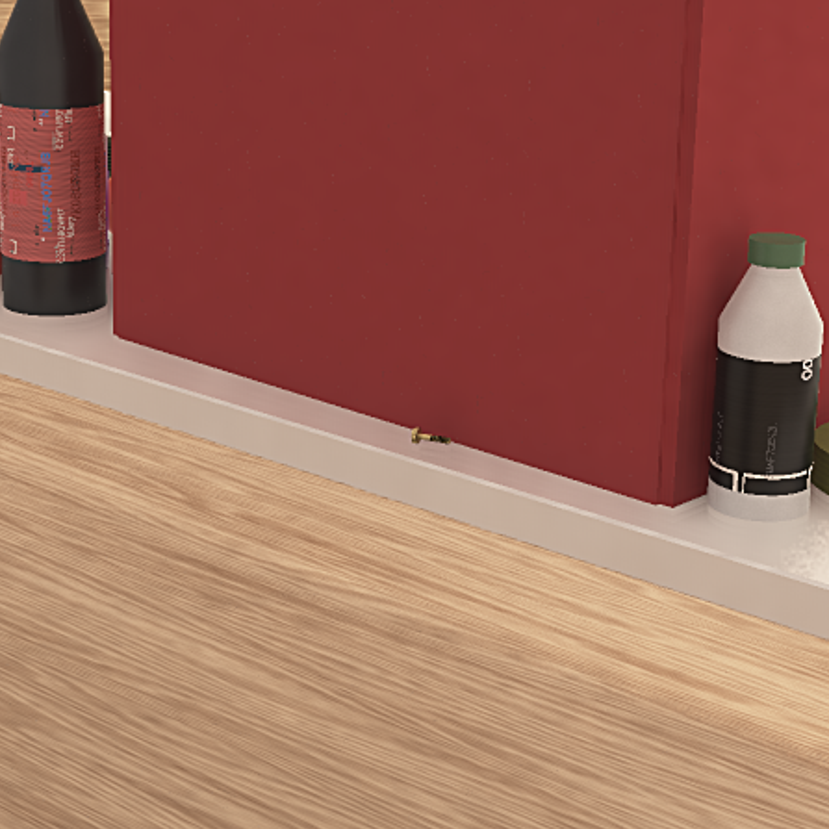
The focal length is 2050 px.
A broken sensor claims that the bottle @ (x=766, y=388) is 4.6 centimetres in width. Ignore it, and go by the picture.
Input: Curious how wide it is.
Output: About 5.4 centimetres.
